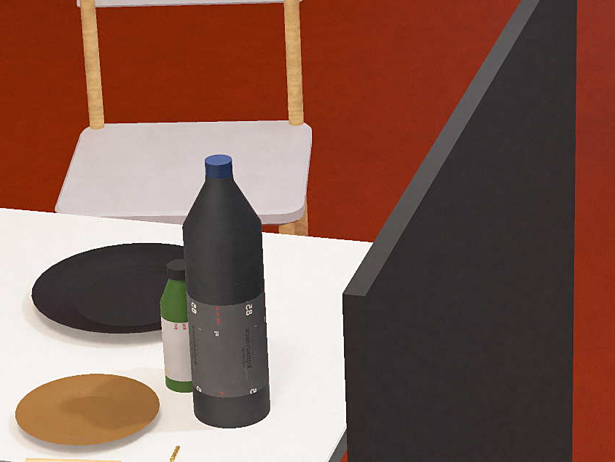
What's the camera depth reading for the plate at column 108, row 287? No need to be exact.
2.9 meters
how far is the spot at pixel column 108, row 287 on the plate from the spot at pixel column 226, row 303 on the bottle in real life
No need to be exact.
0.4 meters
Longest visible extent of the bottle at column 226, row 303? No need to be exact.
0.3 meters
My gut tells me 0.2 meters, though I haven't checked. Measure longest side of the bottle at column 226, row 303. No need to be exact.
0.3 meters
